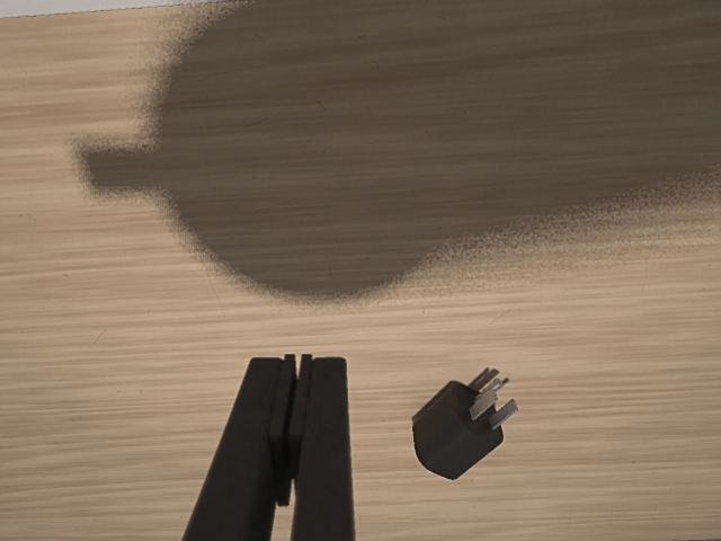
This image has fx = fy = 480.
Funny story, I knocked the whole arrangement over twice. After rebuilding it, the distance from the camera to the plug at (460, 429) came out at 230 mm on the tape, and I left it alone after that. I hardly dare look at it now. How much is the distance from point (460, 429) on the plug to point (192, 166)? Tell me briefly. 170 mm
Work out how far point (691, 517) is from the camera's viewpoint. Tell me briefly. Depth: 325 mm.
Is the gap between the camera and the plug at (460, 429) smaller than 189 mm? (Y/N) N
